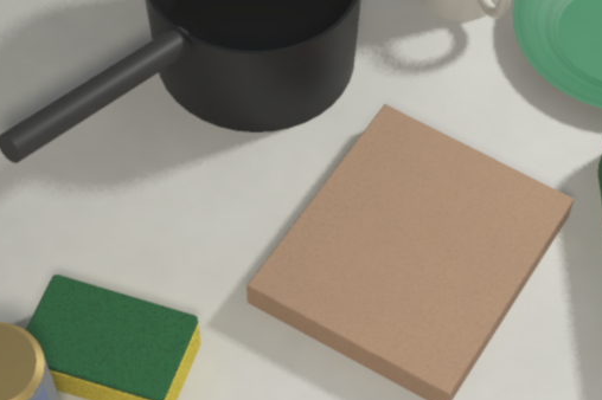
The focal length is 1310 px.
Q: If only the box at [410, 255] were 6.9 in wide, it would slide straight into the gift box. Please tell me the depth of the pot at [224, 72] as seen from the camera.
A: 39.1 in
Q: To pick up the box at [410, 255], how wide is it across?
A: 6.8 in
